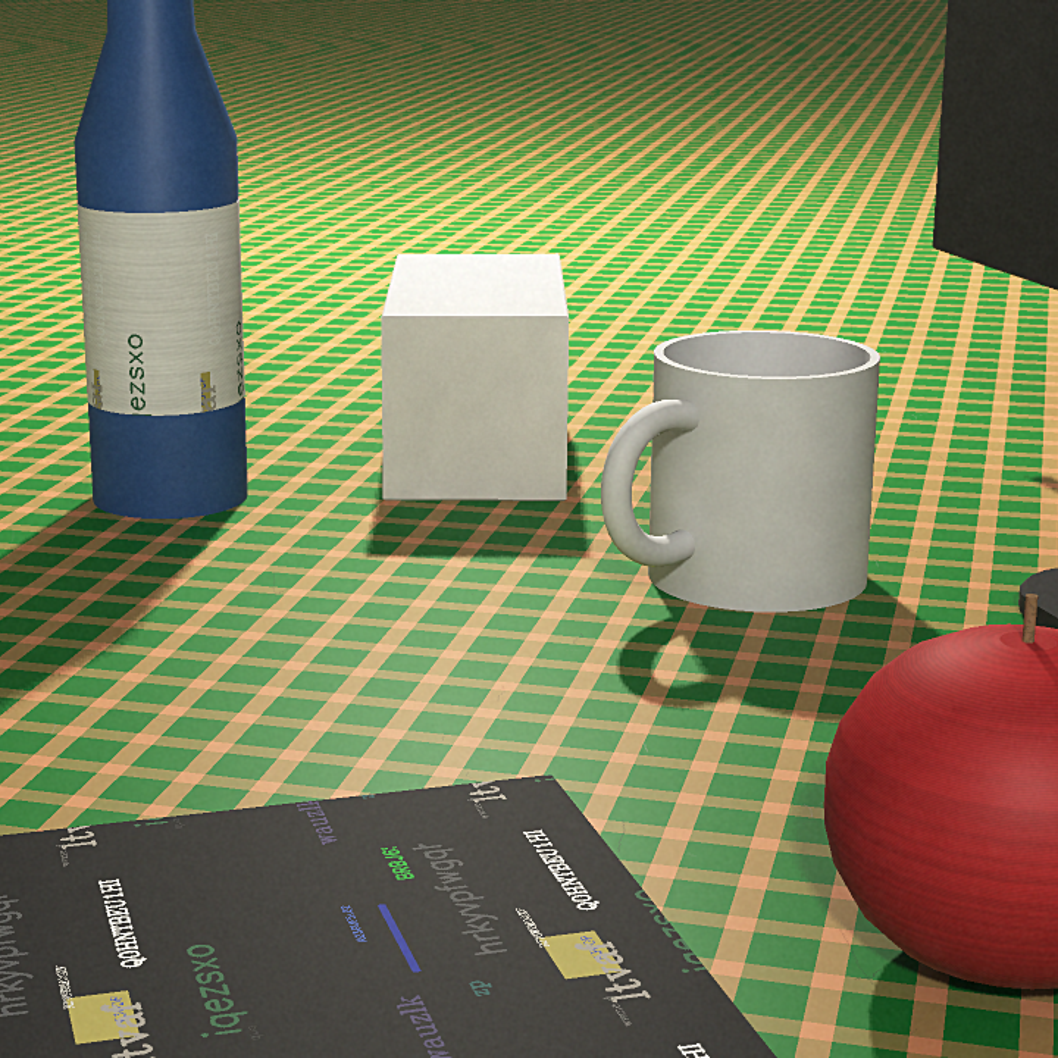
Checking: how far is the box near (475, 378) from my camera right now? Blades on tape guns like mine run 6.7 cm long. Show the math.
Real span ~ 7.0 cm
Edges: (382, 377), (567, 377)
Span in the image = 567 - 382 = 185 px
Focal length ~ 2170 px
Distance from the camera = focal length * real span / span in the image = 2170 * 7.0 / 185 = 82.1 cm
